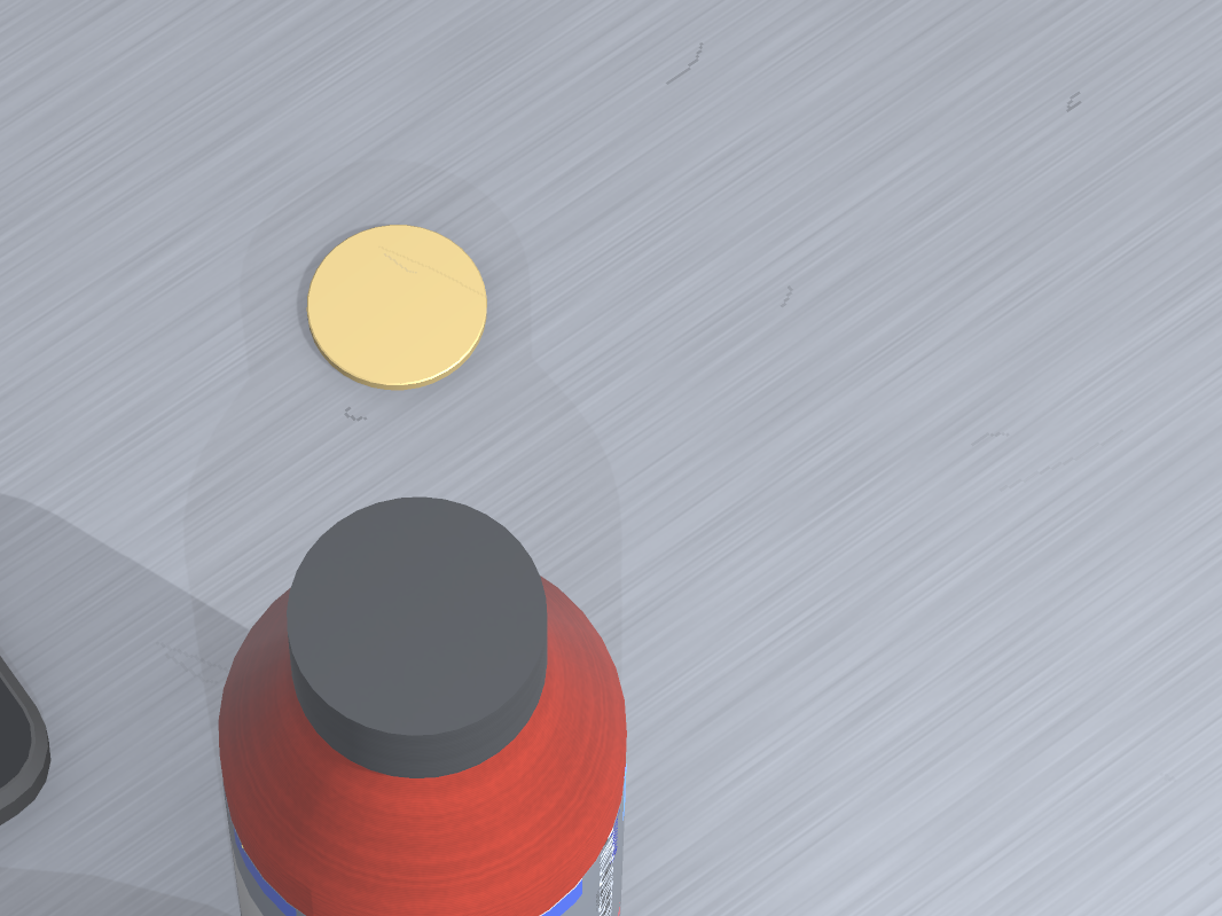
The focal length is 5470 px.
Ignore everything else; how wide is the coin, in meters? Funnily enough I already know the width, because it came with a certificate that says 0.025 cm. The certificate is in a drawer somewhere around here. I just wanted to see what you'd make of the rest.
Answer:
Roughly 0.025 m. The 0.025 cm figure must have the wrong number or unit.
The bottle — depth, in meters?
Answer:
0.622 m
